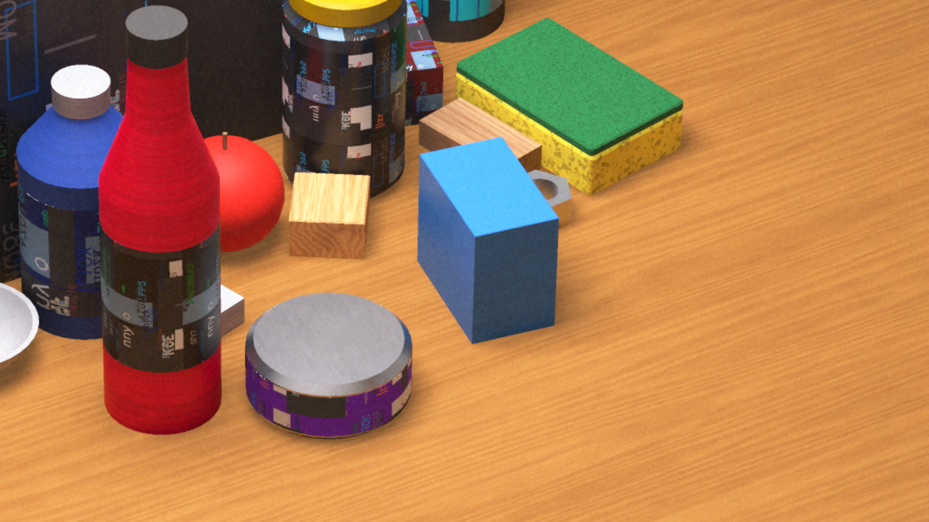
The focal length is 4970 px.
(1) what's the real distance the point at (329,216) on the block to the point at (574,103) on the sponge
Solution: 0.16 metres
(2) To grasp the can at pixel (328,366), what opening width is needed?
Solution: 0.08 metres
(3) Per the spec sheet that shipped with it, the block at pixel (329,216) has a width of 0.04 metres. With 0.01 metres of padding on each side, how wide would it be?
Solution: 0.06 metres
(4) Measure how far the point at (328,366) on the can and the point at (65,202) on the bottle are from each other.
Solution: 0.15 metres
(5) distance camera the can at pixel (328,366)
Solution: 2.41 metres
